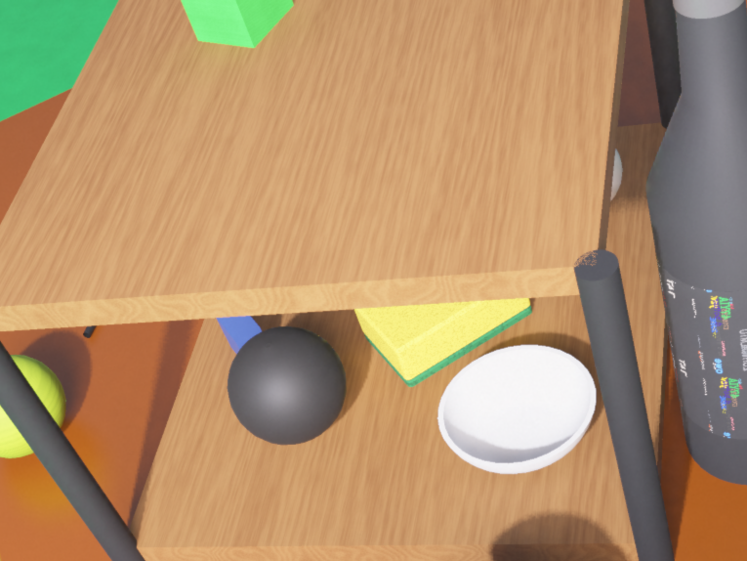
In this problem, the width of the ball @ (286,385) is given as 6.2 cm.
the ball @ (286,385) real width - 6.2 cm.
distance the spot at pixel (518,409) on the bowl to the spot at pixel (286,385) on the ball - 12.2 cm.
